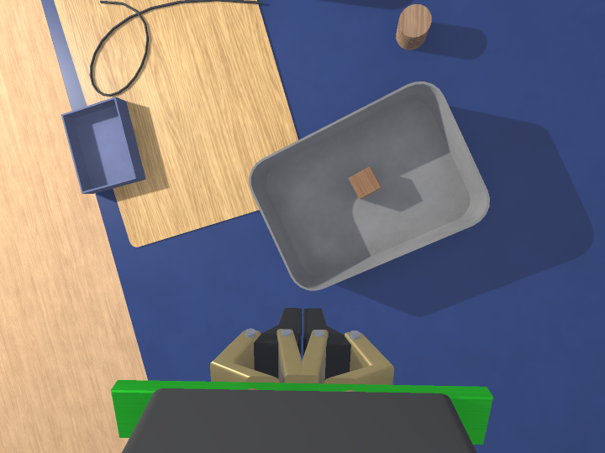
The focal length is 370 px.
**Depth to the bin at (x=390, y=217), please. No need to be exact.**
0.45 metres.

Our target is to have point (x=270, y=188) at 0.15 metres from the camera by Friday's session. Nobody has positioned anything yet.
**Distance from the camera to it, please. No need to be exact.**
0.47 metres.

